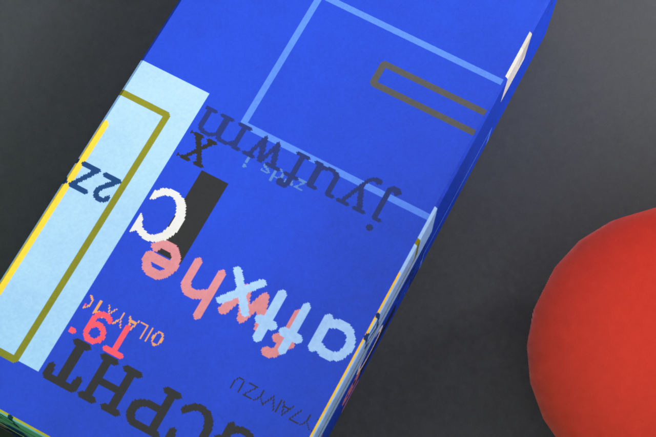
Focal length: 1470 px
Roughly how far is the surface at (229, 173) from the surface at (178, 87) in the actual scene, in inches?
1.1
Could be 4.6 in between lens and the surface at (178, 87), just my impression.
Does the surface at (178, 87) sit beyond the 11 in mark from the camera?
Yep.
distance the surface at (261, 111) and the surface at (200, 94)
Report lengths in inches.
0.7
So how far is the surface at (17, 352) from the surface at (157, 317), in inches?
1.4
